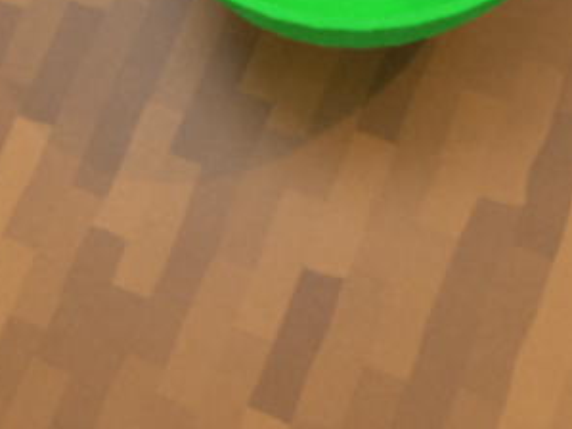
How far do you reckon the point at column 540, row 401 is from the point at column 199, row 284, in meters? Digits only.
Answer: 0.099
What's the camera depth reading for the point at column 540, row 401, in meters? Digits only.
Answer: 0.171
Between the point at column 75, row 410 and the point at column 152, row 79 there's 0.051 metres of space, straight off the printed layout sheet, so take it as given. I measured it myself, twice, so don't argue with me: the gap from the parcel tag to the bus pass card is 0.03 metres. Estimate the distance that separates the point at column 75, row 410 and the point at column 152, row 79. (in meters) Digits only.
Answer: 0.051
